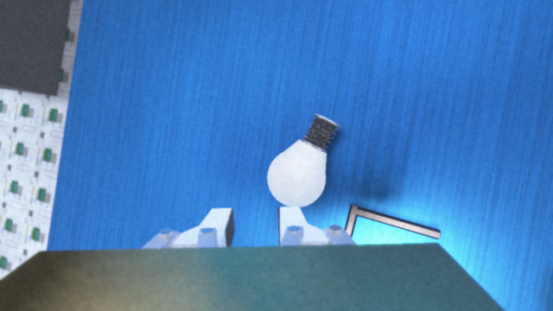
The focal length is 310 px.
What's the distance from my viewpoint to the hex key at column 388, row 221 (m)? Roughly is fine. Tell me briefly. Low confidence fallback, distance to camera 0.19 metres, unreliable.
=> Around 0.17 metres.
